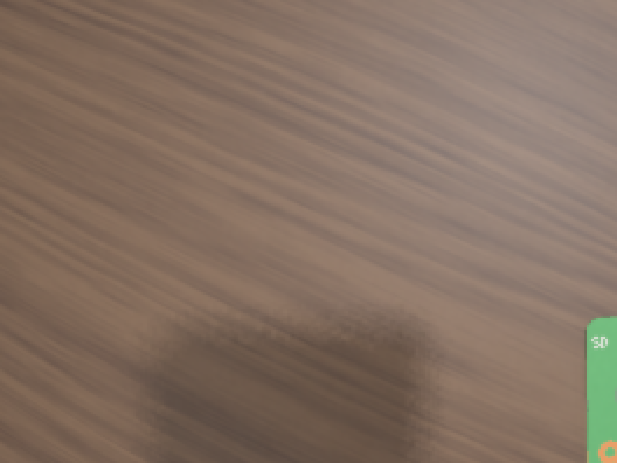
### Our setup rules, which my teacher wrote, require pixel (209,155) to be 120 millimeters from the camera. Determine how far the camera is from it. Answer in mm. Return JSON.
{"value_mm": 160}

